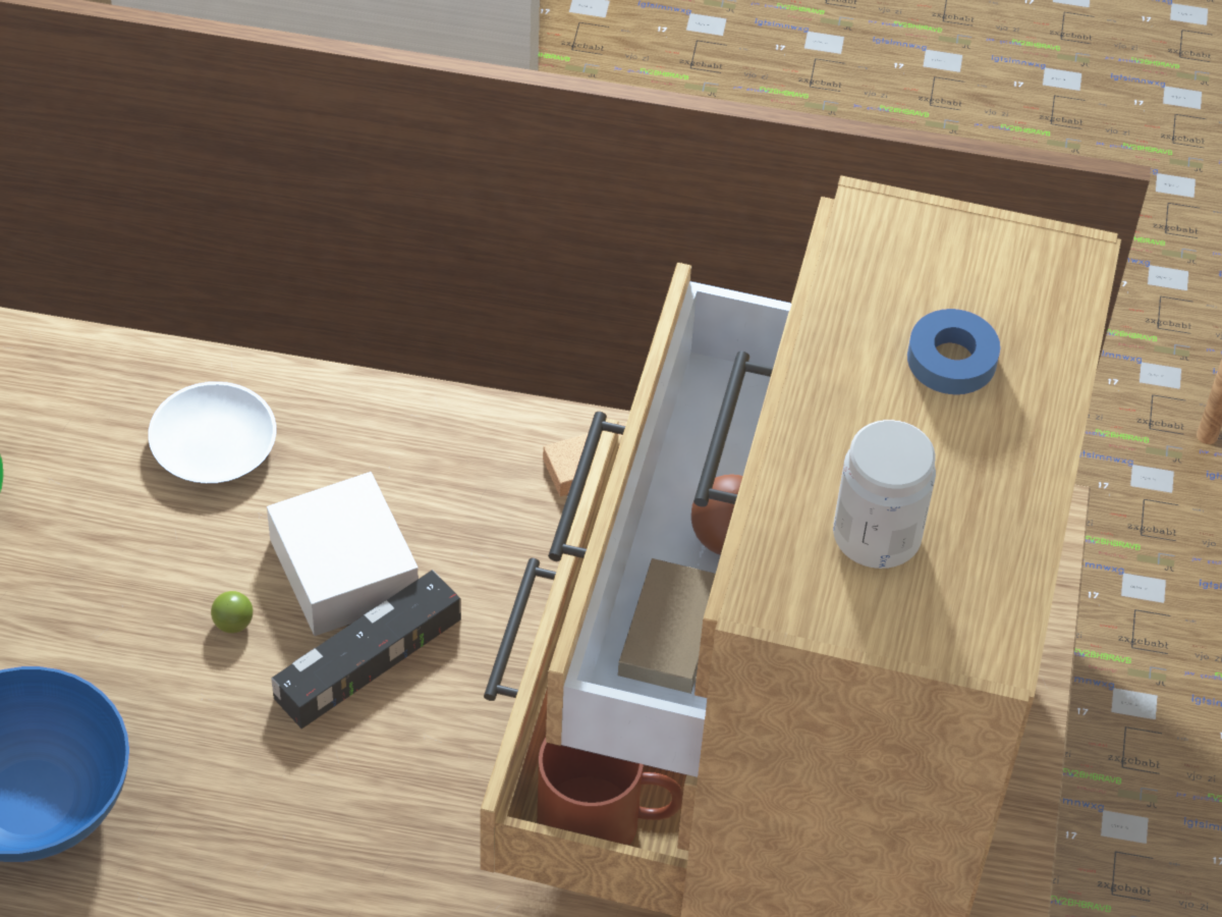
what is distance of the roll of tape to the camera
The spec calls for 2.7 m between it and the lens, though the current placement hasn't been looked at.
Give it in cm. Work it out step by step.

True size ~ 6.7 cm
Endpoints: (910, 342), (997, 361)
Size in pixels = sqrt((997 - 910)**2 + (361 - 342)**2) = 89 px
Focal length ~ 2800 px
Depth = focal length * true size / size in pixels = 2800 * 6.7 / 89 = 210.8 cm
